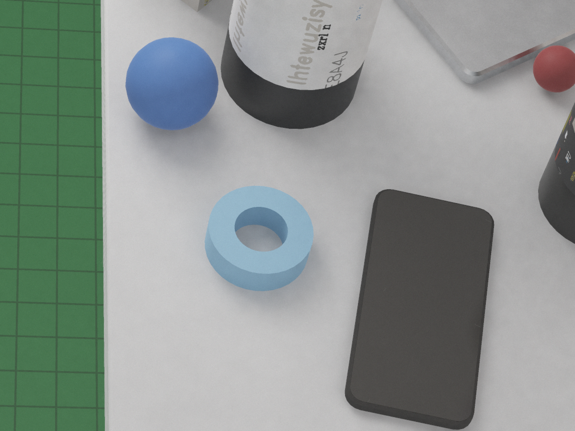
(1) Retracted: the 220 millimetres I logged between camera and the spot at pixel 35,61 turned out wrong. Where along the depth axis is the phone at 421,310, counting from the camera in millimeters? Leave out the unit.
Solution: 1183
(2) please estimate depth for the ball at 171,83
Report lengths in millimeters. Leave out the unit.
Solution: 1196
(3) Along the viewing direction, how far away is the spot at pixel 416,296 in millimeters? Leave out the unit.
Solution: 1188
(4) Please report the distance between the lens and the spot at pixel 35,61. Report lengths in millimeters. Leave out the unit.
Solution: 2305
